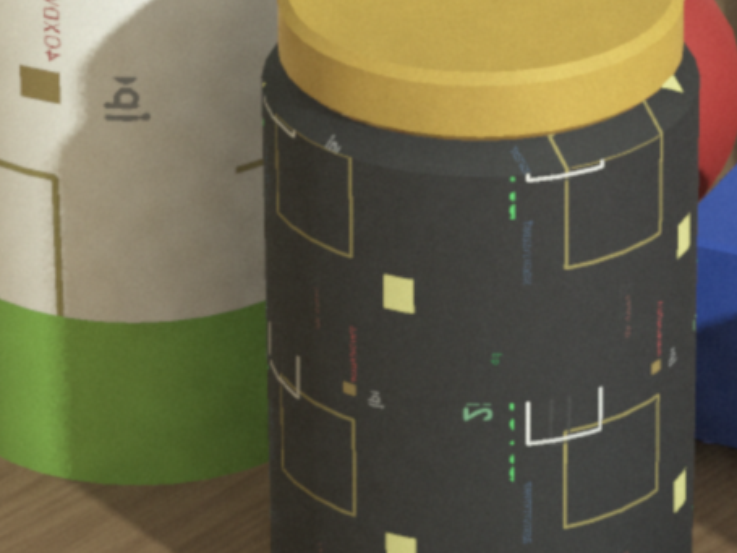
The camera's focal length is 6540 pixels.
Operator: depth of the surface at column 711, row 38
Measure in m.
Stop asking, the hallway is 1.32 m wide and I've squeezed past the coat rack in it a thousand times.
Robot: 1.47 m
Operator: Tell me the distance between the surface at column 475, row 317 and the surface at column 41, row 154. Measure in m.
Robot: 0.13 m
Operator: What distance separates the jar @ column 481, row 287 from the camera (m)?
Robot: 1.29 m
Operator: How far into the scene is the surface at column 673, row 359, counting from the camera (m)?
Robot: 1.33 m
